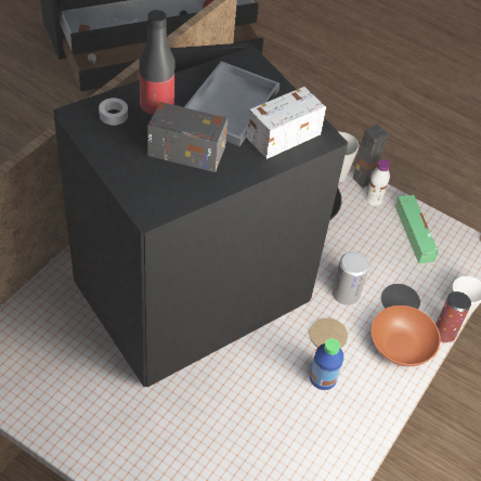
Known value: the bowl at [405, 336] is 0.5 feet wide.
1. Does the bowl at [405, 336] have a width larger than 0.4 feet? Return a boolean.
true
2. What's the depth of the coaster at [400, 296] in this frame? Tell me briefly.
6.7 feet from the camera.
